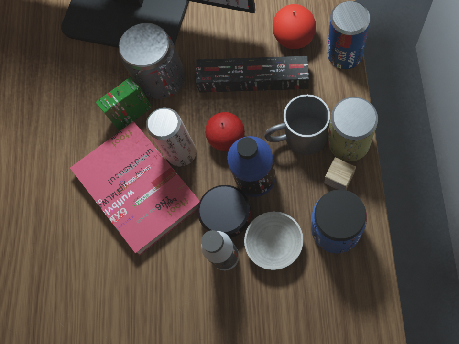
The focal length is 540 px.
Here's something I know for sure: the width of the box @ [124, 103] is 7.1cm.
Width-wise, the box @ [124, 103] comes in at 7.1cm.
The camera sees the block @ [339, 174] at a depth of 88.6cm.
